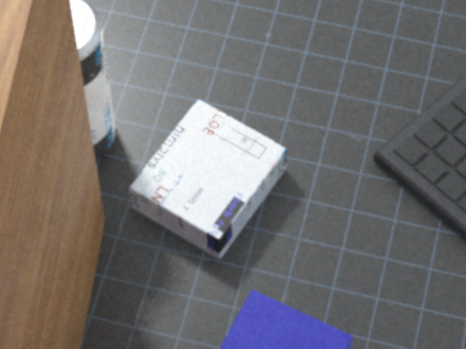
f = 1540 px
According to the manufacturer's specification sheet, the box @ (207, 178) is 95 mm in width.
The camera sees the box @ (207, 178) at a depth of 1288 mm.
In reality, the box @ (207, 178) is 95 mm wide.
